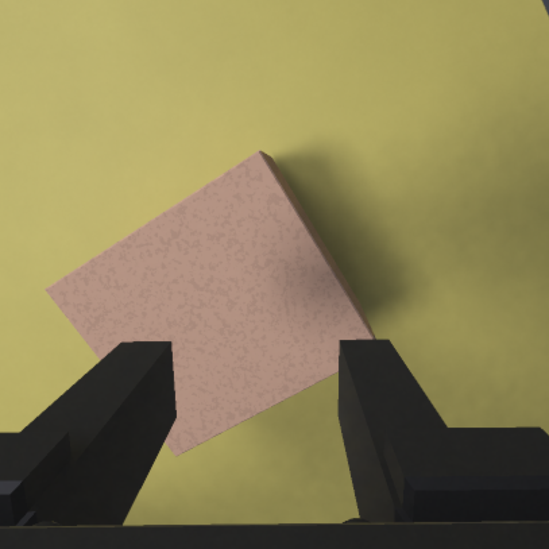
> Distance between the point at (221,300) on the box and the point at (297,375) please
The distance is about 0.055 metres.
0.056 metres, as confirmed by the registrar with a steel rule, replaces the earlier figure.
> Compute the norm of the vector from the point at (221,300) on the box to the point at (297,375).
The answer is 0.056 metres.
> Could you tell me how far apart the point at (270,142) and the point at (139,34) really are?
It comes to 0.101 metres.
